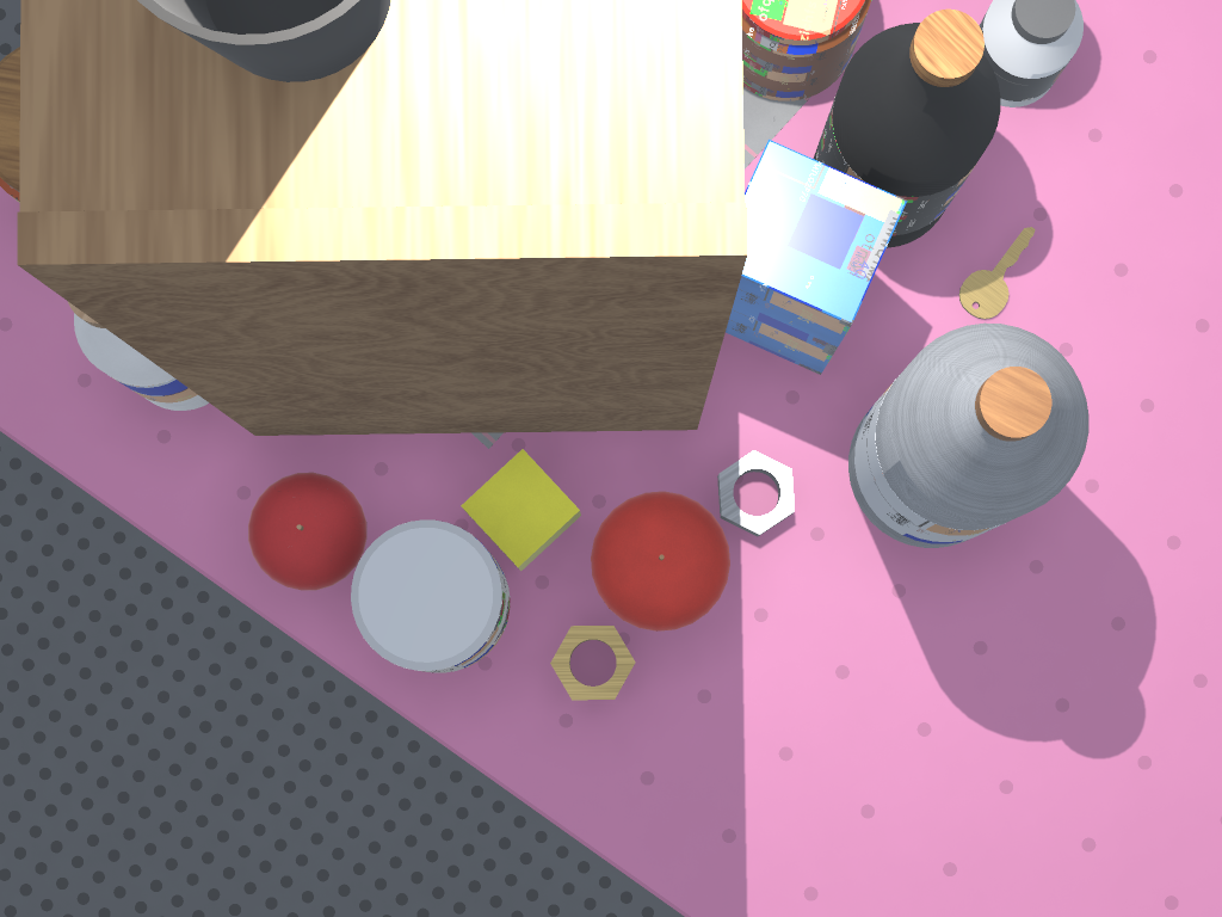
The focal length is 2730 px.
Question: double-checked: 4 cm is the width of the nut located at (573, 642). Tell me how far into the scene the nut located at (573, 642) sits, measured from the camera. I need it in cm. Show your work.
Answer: Actual size = 4.0 cm (from the question)
Opposite edges: (551, 662), (635, 662)
Apparent size = 635 - 551 = 84 px
Depth = focal length · actual size / apparent size = 2730 · 4.0 / 84 = 130.0 cm
